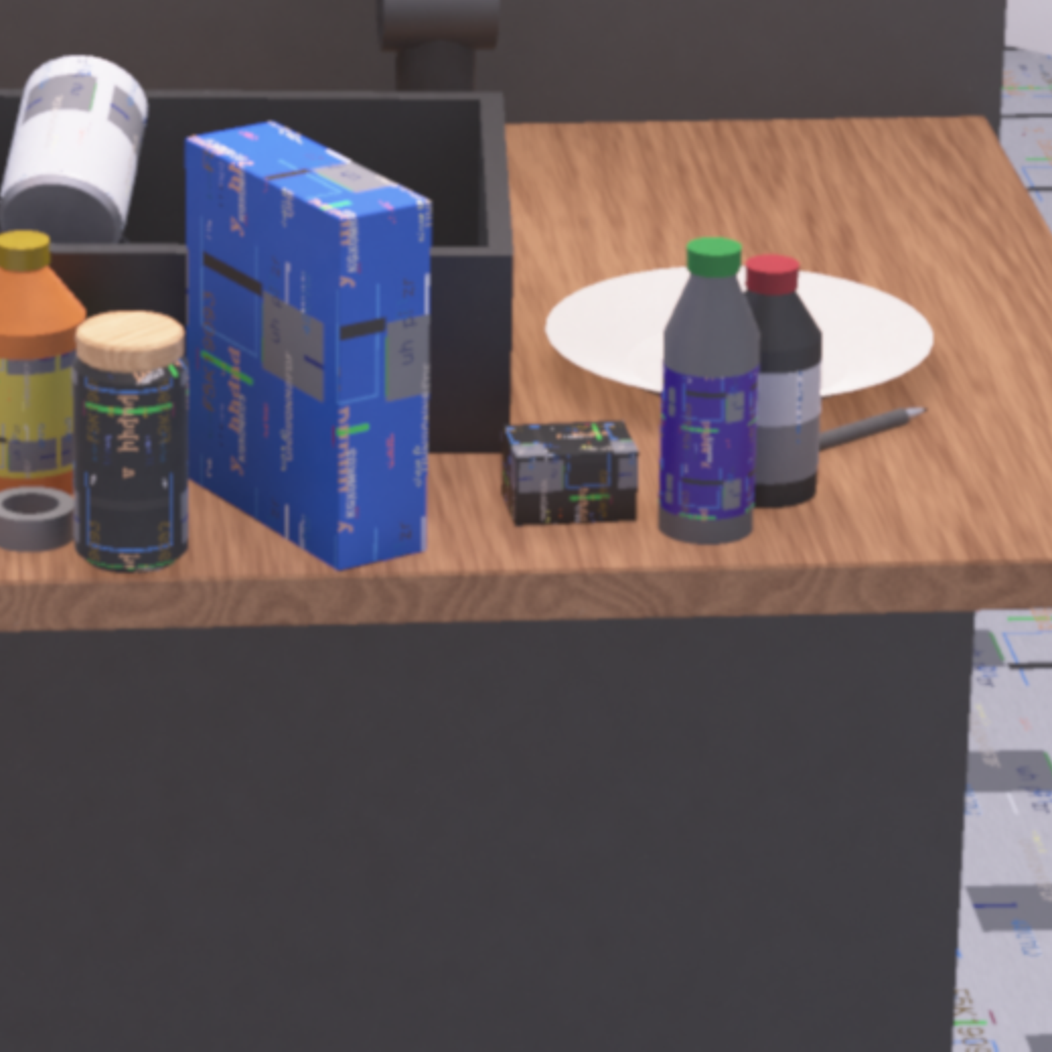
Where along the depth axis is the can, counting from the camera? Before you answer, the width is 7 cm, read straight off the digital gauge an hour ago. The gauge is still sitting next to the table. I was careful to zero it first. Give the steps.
True size = 7.0 cm (from the question)
Endpoints: (15, 138), (134, 164)
Size in the image = √((134 − 15)² + (164 − 138)²) = 122 px
Focal length ≈ 5560 px
Distance from the camera = focal length × true size ÷ size in the image = 5560 × 7.0 ÷ 122 = 319.0 cm
